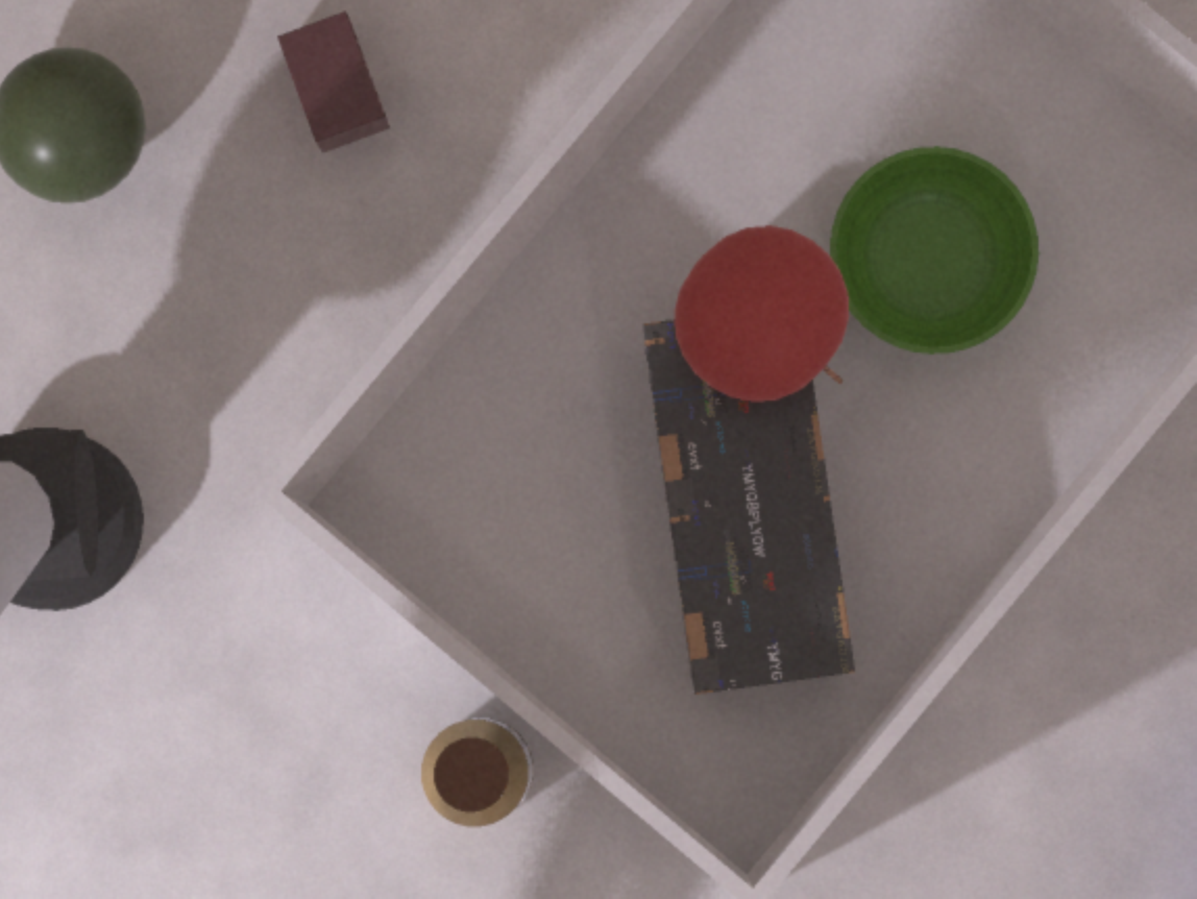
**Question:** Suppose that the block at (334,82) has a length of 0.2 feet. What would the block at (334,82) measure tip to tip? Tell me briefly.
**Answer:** 0.2 feet, as you mentioned.

